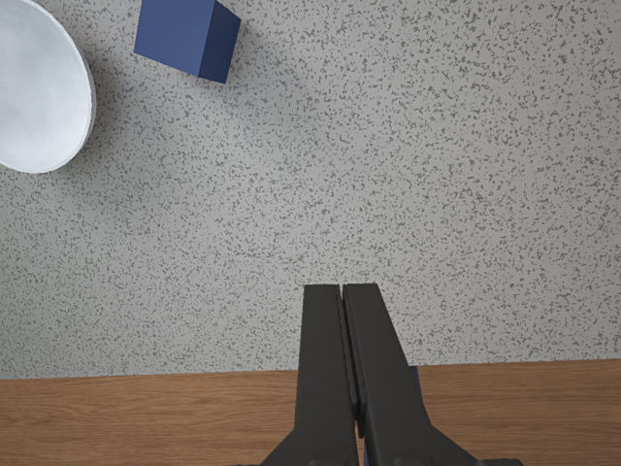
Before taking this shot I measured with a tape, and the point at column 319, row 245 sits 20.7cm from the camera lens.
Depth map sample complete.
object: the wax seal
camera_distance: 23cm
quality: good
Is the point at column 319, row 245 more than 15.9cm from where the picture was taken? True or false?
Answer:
true
